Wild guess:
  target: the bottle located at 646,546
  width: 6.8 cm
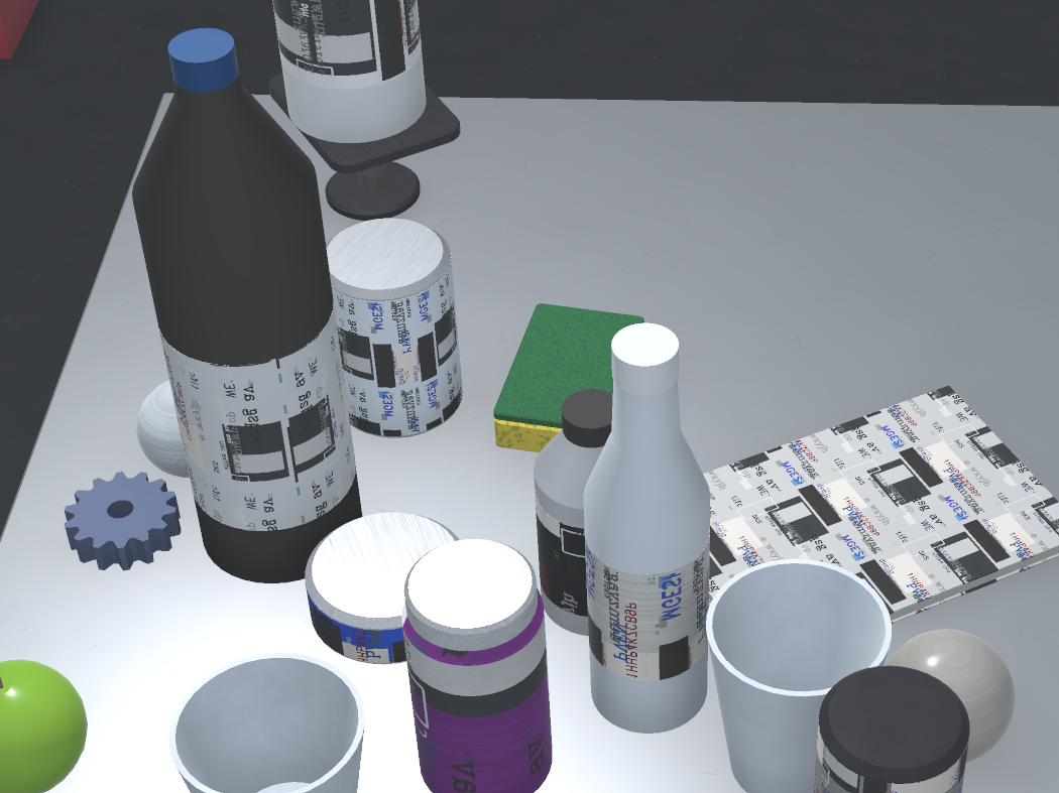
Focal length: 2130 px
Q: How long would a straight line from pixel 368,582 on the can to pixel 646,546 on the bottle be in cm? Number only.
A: 19
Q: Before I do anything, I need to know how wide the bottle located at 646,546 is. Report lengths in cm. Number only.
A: 5.8
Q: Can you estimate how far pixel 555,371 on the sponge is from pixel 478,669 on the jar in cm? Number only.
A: 31.3
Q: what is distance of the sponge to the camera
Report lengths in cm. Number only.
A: 124.4
